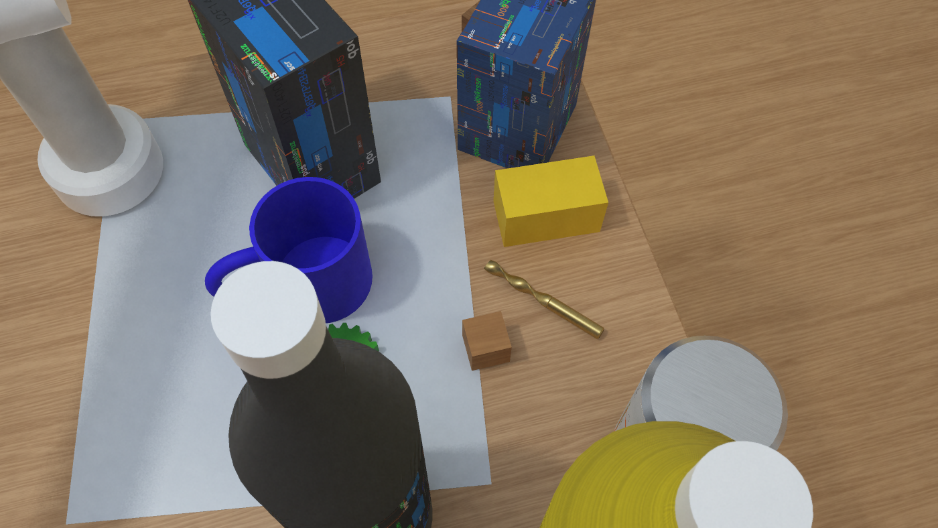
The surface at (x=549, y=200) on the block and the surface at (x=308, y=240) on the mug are 0.168 metres apart.
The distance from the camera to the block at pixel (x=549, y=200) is 0.565 metres.
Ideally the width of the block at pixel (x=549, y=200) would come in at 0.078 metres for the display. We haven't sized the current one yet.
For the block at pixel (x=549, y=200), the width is 0.074 metres.
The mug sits 0.59 metres from the camera.
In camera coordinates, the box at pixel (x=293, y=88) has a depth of 0.479 metres.
